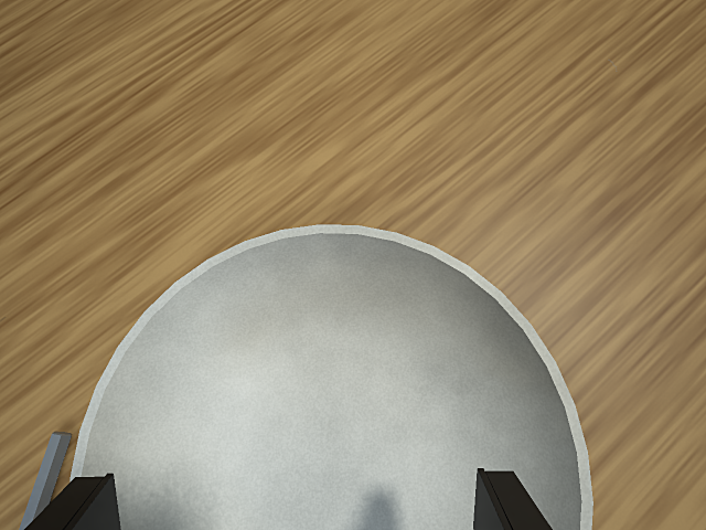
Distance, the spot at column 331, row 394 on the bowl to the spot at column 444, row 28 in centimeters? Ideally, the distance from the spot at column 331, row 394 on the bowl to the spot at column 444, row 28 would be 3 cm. Approx. 17 cm.
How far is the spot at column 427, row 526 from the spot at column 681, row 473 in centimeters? Approx. 9 cm.
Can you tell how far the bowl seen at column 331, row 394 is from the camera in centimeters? Approx. 16 cm.
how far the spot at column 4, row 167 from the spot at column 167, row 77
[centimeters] Approx. 8 cm.
